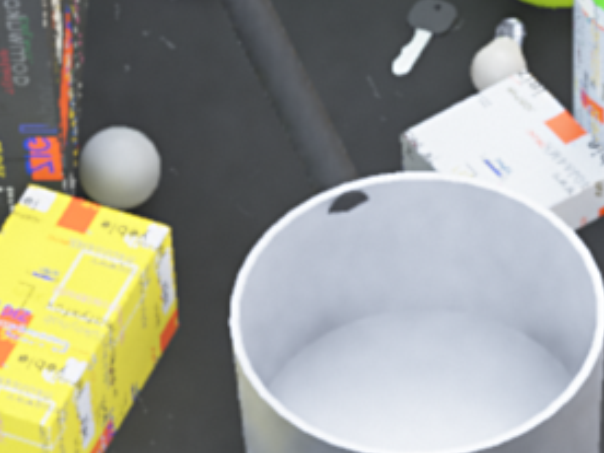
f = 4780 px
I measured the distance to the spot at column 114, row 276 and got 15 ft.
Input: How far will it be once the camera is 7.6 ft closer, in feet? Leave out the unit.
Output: 7.4
